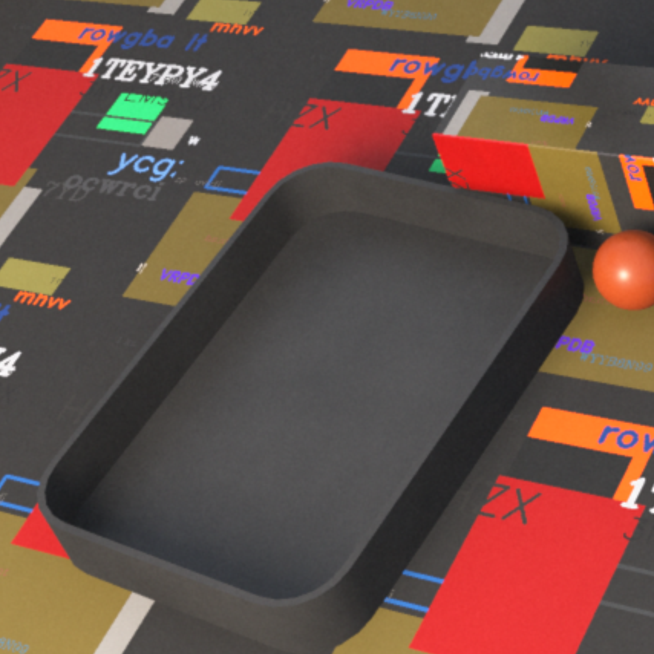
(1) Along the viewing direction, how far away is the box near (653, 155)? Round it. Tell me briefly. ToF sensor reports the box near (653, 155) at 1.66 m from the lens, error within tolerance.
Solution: The camera sees the box near (653, 155) at a depth of 1.66 m.
